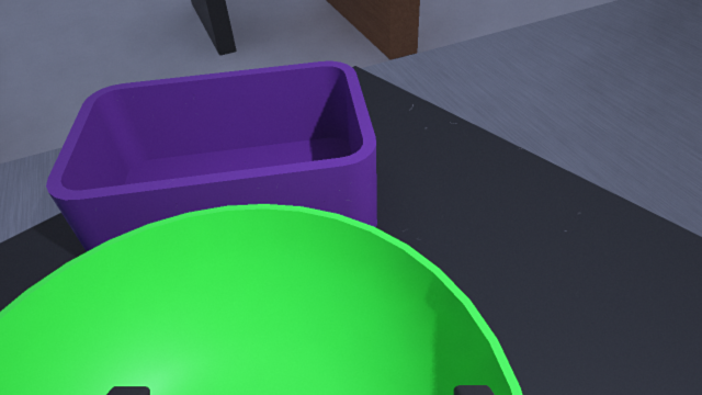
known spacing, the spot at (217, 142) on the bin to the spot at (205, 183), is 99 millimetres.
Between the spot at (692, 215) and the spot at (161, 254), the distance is 257 millimetres.
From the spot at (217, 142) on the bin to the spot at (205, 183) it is 99 millimetres.
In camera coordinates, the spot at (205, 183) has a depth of 208 millimetres.
